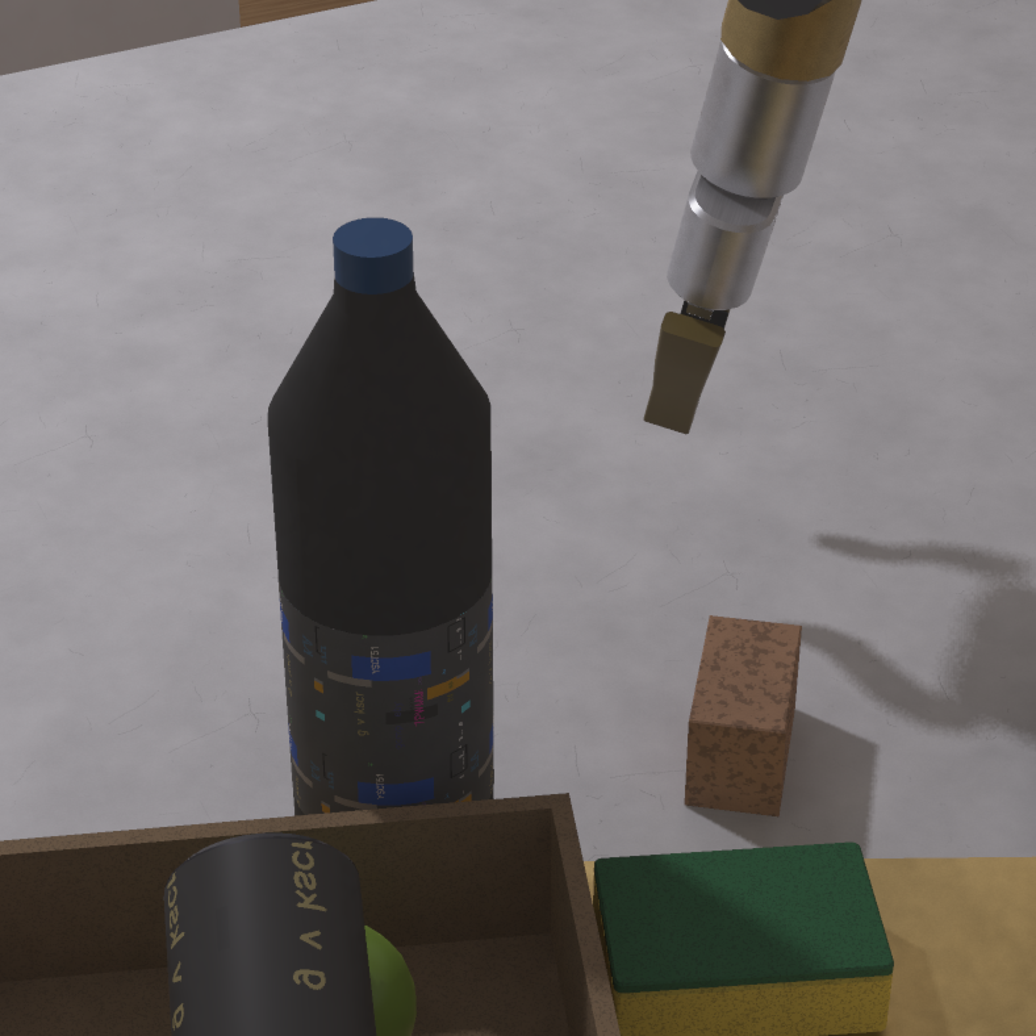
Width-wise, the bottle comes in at 3.3in.
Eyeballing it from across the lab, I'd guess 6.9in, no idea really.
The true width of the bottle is 3.3in.
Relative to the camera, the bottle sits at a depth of 39.1in.
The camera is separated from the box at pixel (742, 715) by 44.9in.
